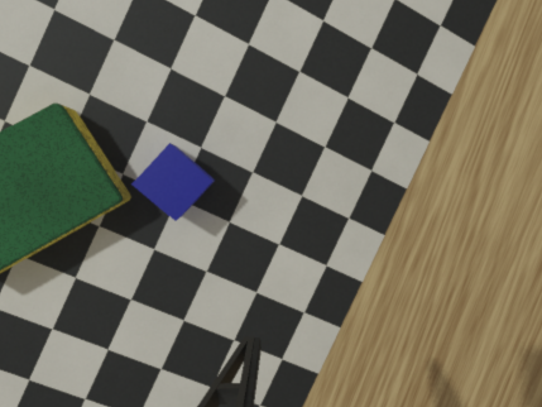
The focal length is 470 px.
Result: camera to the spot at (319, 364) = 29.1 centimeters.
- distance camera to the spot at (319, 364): 29.1 centimeters
